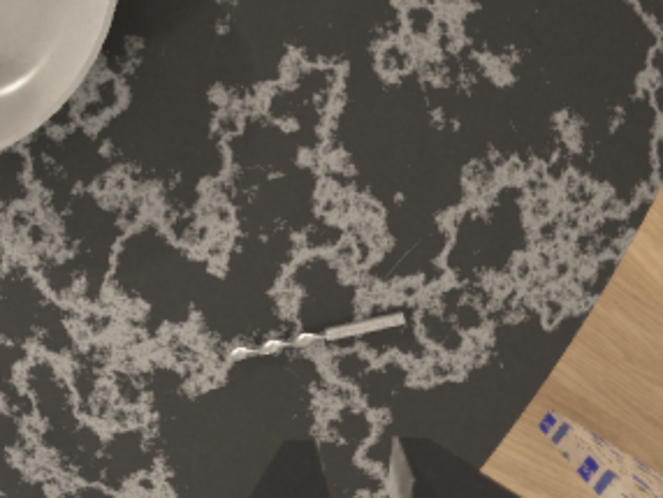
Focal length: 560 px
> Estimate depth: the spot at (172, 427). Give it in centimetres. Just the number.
25.5
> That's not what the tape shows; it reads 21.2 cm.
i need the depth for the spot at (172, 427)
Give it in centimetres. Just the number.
21.2
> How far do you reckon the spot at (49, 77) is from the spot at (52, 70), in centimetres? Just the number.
0.3
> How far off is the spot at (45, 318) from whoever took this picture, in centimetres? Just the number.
19.7
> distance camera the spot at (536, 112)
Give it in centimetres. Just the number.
20.5
